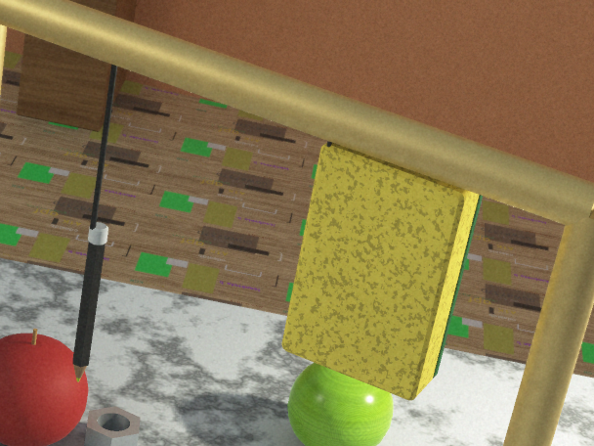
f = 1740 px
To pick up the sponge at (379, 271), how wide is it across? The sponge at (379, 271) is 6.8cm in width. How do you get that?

Actual size ≈ 6.8 cm, as given
Answer: 6.8 cm
